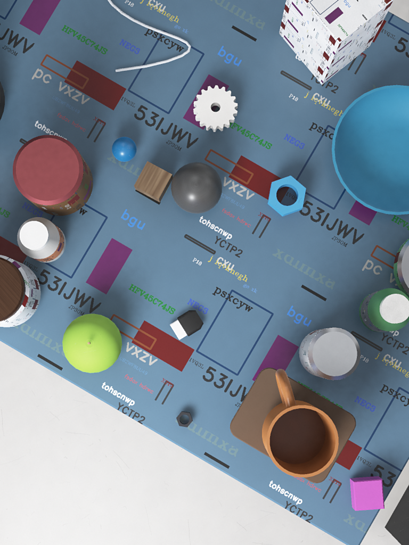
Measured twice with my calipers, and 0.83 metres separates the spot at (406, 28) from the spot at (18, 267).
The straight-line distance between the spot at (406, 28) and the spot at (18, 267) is 0.83 metres.
